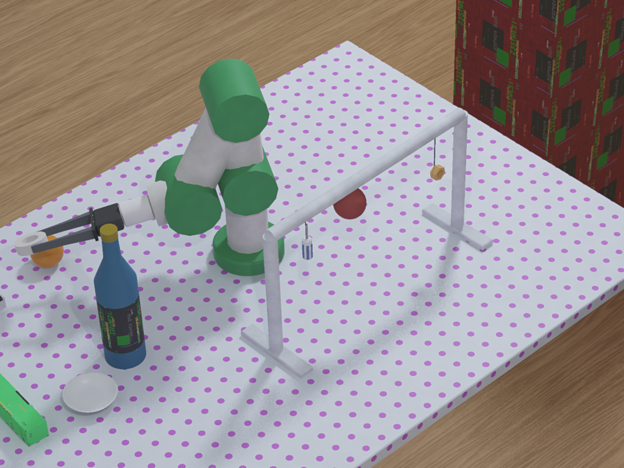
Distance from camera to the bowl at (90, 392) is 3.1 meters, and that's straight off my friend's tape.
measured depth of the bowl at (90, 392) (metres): 3.1
